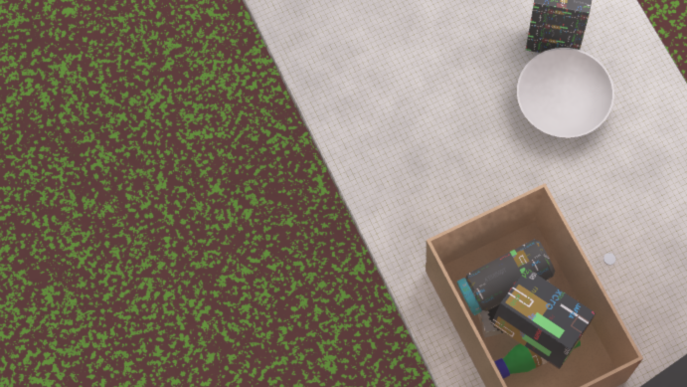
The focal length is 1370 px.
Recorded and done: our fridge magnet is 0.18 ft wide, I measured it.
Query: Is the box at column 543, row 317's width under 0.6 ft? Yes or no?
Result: Yes
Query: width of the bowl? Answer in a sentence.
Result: It measures about 0.5 ft.
